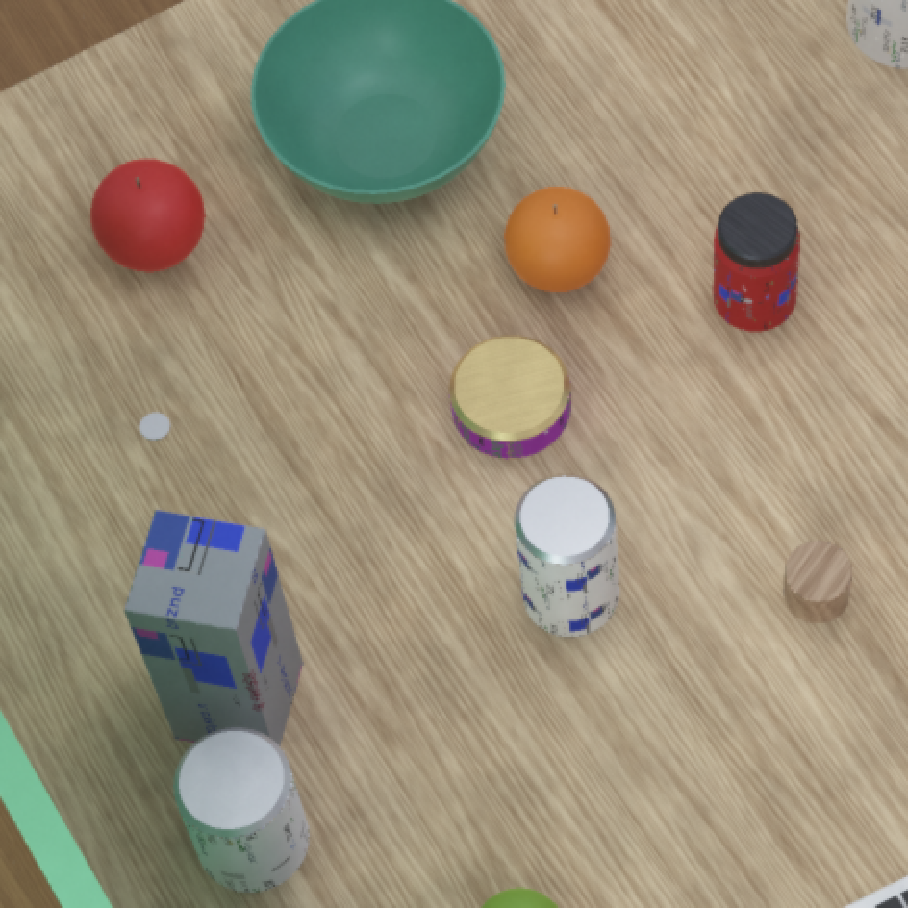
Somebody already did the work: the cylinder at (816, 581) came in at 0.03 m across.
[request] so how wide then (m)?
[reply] 0.03 m
